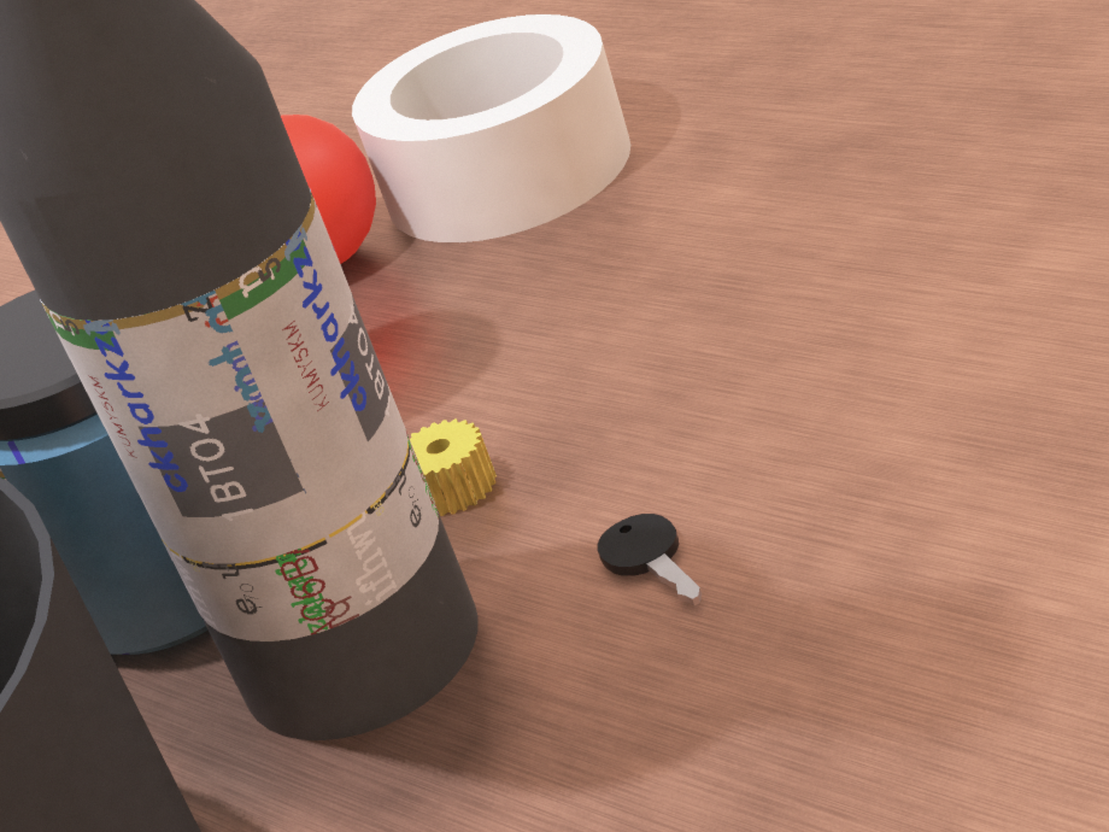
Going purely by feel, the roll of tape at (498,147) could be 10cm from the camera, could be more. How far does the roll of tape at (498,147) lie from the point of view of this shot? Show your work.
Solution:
True size ≈ 10.6 cm
Edge pixels: (373, 169), (615, 88)
Apparent size = sqrt((615 - 373)^2 + (169 - 88)^2) = 255 px
Focal length ≈ 1920 px
Distance from the camera = focal length * true size / apparent size = 1920 * 10.6 / 255 = 79.8 cm
